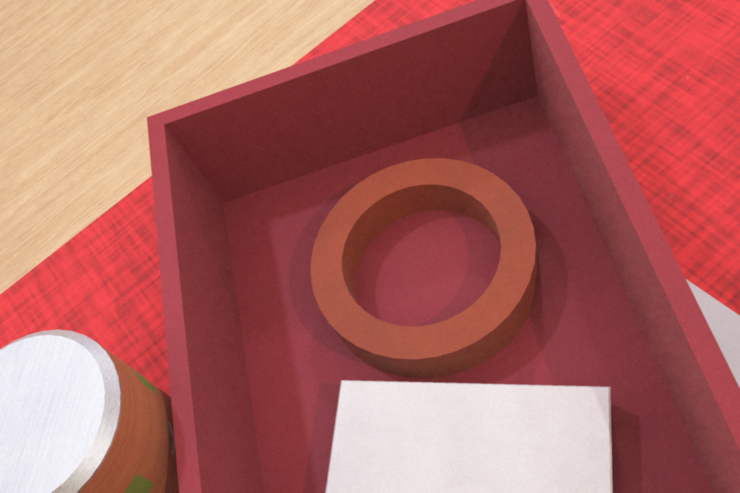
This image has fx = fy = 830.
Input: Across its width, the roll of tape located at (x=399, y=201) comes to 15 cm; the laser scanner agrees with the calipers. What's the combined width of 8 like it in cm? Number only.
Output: 120
